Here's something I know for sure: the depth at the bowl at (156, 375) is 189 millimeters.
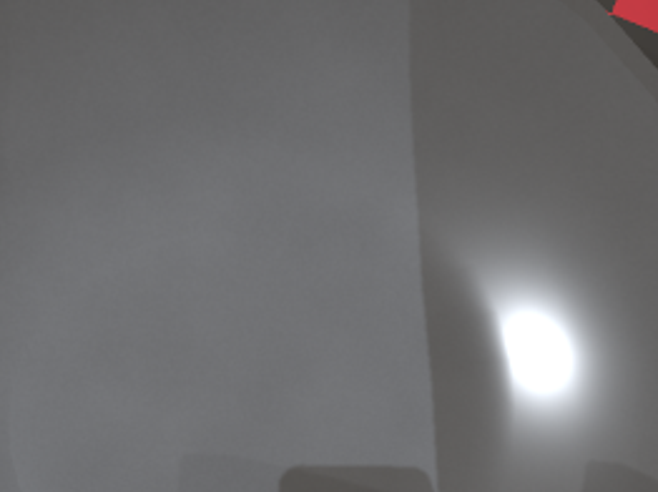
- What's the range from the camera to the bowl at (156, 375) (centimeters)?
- 18.9 cm
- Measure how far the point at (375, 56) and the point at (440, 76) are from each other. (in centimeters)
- 1.5 cm
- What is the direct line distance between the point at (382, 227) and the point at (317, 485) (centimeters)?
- 7.6 cm
